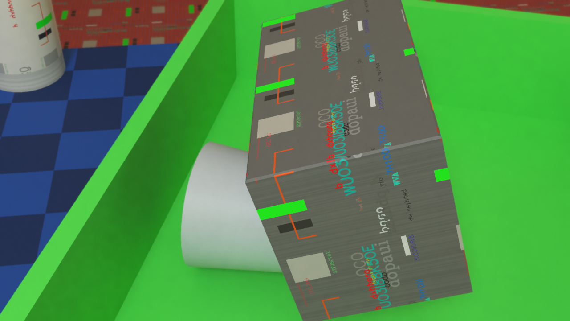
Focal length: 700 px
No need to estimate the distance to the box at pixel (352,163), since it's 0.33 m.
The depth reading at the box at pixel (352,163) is 0.33 m.
